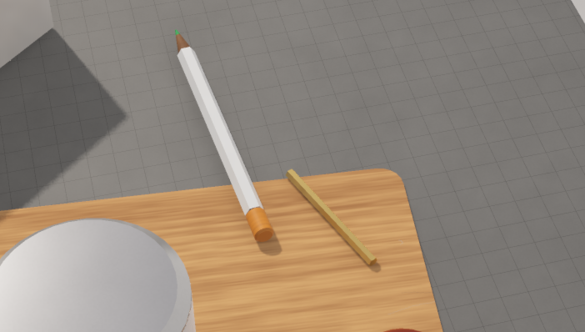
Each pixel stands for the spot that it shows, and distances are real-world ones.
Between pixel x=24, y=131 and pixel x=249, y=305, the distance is 149 millimeters.
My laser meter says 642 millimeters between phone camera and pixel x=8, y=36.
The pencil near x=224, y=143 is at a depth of 602 millimeters.
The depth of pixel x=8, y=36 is 642 millimeters.
